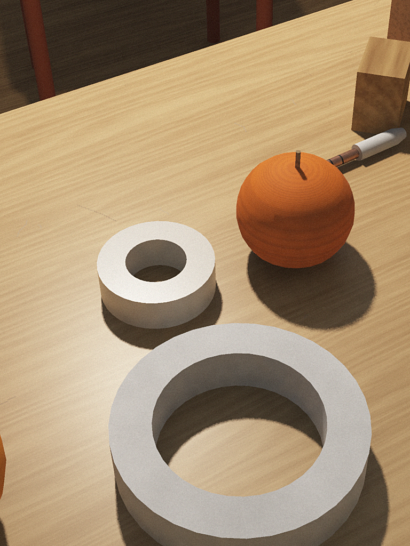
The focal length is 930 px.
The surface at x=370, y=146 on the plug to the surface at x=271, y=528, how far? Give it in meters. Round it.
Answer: ~0.27 meters
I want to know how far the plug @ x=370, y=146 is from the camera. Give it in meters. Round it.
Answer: 0.56 meters, roughly.
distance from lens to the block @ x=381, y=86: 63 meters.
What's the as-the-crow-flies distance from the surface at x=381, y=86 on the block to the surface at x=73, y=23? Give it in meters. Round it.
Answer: It comes to 1.64 meters.
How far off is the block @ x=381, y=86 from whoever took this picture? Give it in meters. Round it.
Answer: That 63 meters doesn't fit this picture. I'd estimate 0.56 meters.
